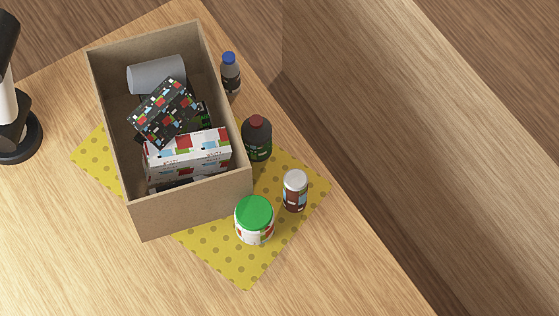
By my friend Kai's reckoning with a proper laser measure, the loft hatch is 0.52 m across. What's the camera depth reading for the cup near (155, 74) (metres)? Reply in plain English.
It's 1.82 m away.
